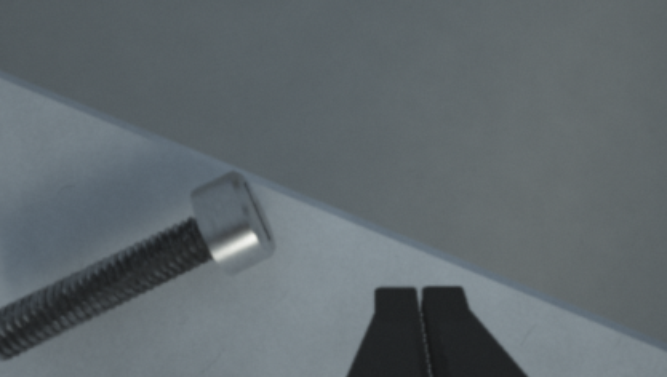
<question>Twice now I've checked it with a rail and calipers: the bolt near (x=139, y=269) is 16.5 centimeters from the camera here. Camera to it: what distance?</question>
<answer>16.5 centimeters</answer>
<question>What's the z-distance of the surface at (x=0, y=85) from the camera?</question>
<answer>about 19.5 centimeters</answer>
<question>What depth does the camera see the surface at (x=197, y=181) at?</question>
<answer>about 18.7 centimeters</answer>
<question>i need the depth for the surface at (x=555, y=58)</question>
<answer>about 113.9 centimeters</answer>
